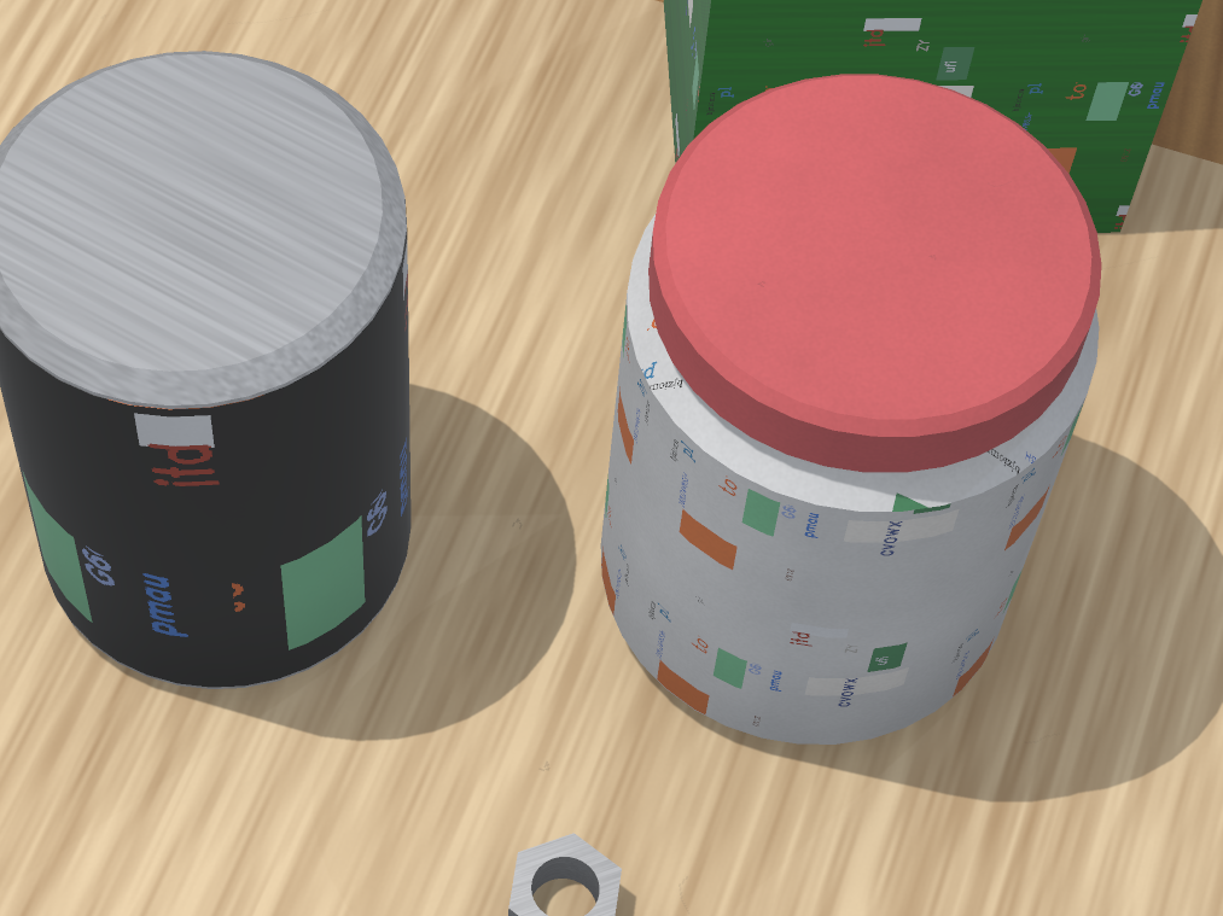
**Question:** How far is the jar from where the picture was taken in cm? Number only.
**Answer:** 44.1

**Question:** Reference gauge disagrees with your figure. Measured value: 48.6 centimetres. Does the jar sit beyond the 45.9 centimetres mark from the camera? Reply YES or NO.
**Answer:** YES.

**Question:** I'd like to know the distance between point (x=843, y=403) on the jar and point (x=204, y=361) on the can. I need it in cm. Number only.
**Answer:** 11.3

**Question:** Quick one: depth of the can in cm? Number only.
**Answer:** 49.7

